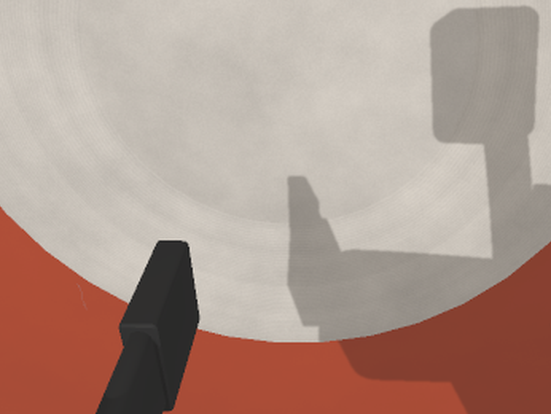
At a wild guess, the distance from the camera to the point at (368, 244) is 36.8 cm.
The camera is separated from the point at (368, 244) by 26.3 cm.
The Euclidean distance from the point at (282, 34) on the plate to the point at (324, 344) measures 17.1 cm.
